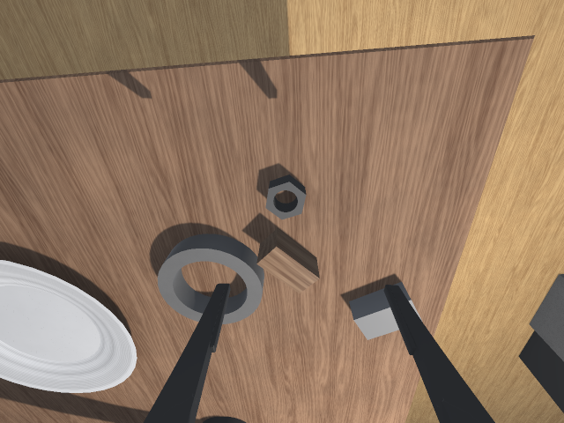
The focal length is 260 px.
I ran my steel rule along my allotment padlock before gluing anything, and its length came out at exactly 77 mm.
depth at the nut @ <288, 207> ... 232 mm
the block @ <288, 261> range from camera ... 234 mm
